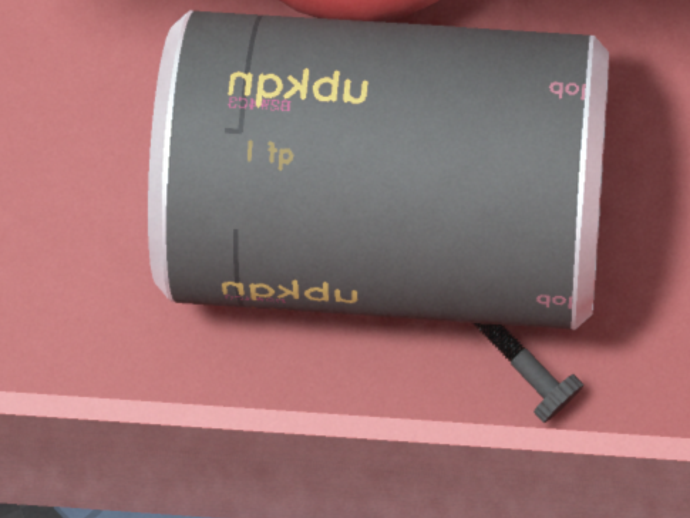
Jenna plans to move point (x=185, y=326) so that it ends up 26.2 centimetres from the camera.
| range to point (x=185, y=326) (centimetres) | 95.9 |
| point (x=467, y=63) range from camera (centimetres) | 89.7 |
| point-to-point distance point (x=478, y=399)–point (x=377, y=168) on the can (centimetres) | 9 |
